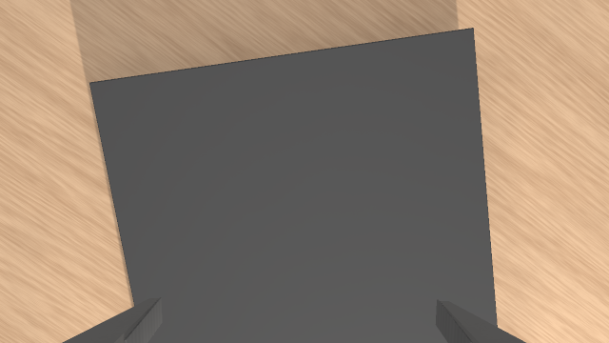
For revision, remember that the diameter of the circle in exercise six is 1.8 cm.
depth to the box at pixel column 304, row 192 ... 23.8 cm
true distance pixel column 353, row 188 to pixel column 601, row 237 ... 17.8 cm
